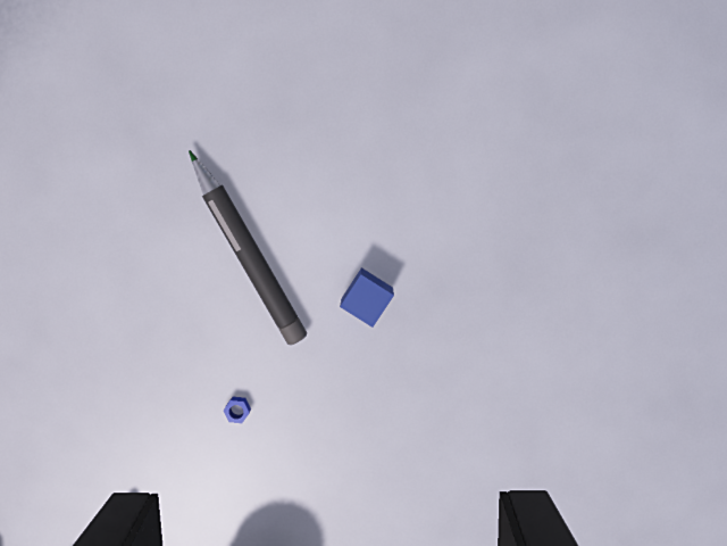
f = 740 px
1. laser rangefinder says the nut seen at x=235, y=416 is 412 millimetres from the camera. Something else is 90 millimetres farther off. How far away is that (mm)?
502 millimetres
